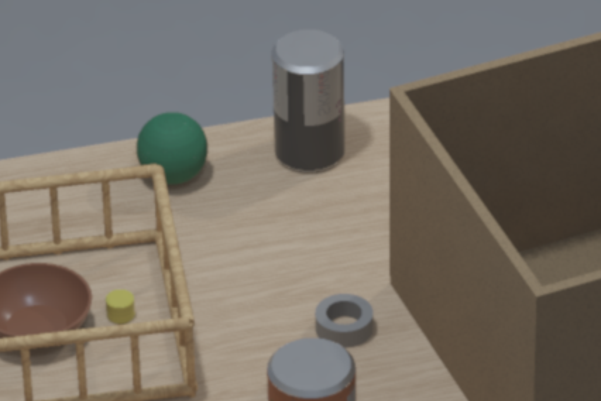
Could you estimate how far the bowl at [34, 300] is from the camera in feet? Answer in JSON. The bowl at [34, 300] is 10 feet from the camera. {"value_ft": 10}
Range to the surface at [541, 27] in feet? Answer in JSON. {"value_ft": 14.8}
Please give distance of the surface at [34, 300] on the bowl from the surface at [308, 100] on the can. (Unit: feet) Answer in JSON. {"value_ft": 0.9}
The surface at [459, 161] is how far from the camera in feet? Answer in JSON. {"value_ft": 9.9}
